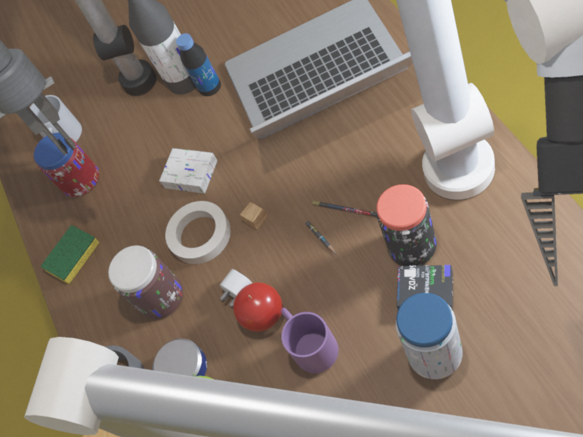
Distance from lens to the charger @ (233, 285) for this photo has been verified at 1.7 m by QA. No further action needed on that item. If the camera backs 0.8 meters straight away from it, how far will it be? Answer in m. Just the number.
2.5
